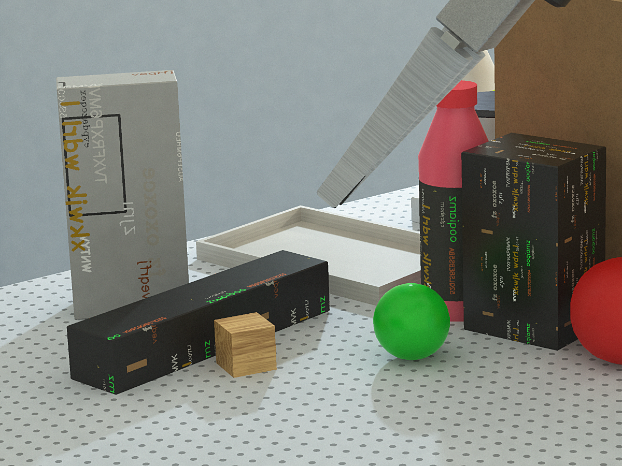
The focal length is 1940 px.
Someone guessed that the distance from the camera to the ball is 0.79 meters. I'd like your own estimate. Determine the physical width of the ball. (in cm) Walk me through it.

Depth ≈ 127.5 cm
Endpoints: (373, 321), (449, 321)
Span in the image = 449 - 373 = 76 px
Real span = depth * span in the image / focal length = 127.5 * 76 / 1940 = 5.0 cm
